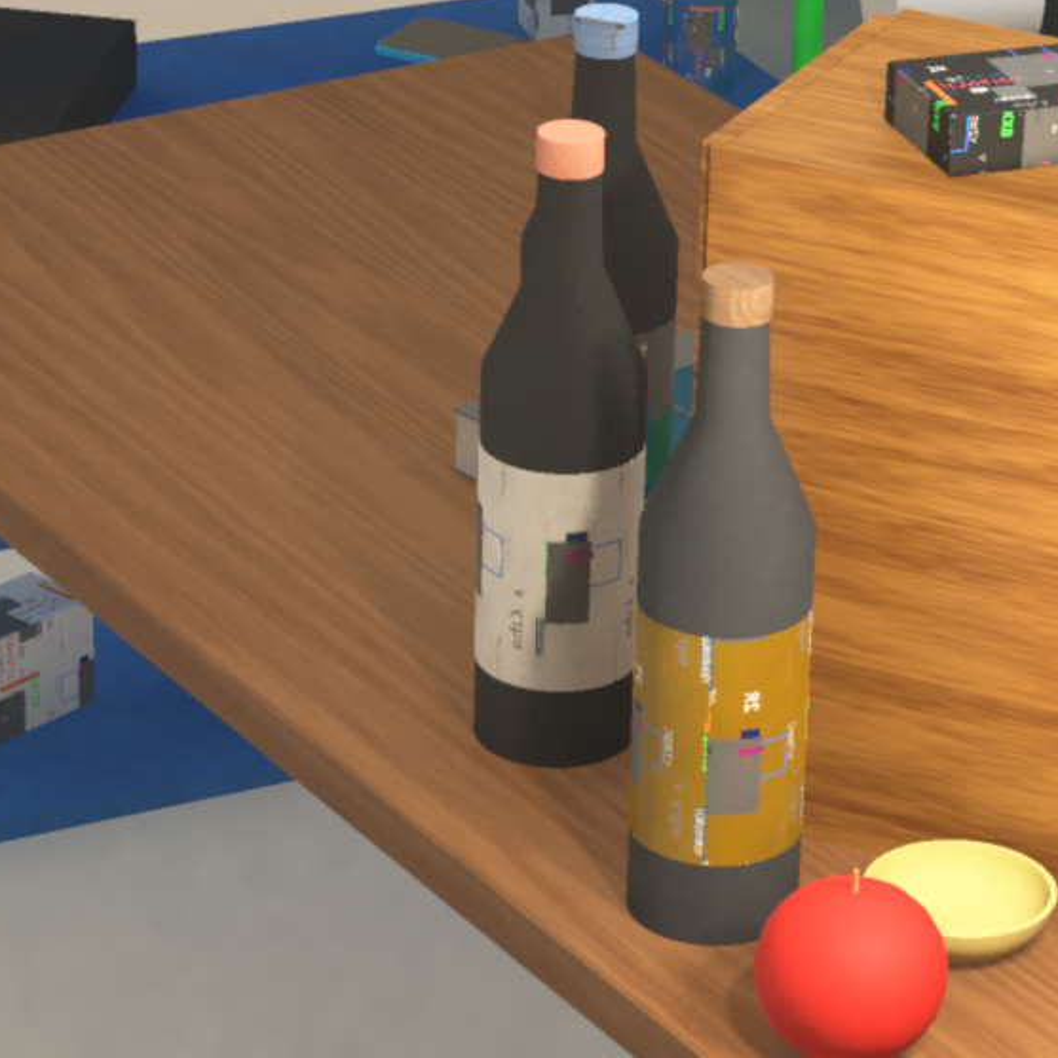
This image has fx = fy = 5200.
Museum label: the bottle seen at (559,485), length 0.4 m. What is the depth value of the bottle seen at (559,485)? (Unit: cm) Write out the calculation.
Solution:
Real size ≈ 40.0 cm, as given
Edge pixels: (552, 766), (572, 121)
Size in the image = √((572 − 552)² + (766 − 121)²) = 645 px
Depth = focal length × real size / size in the image = 5200 × 40.0 / 645 = 322.5 cm
